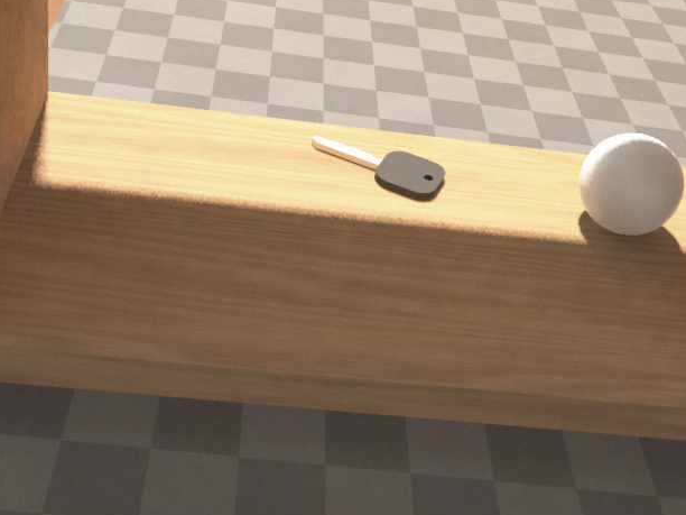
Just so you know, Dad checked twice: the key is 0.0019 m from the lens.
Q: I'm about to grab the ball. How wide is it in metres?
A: 0.04 m
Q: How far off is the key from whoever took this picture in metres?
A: Roughly 0.431 m. The 0.0019 m figure must have the wrong number or unit.
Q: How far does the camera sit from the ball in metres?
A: 0.399 m
